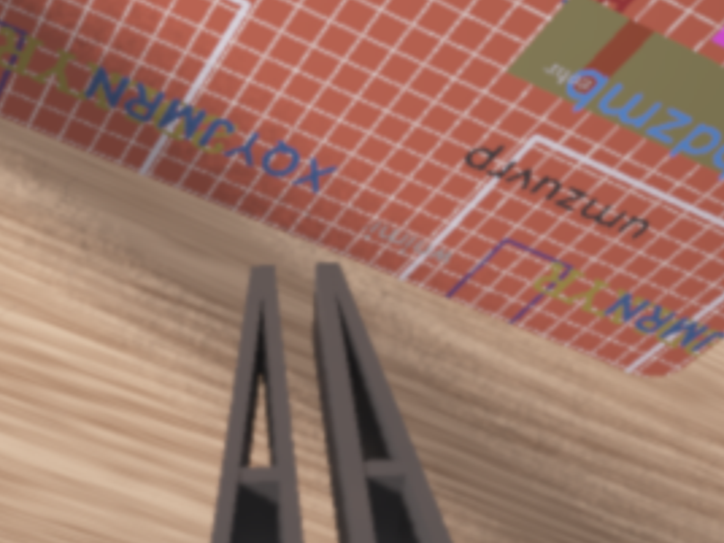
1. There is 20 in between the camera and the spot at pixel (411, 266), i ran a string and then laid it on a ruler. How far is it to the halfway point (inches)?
10 in
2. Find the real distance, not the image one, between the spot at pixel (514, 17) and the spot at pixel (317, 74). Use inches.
2.8 in
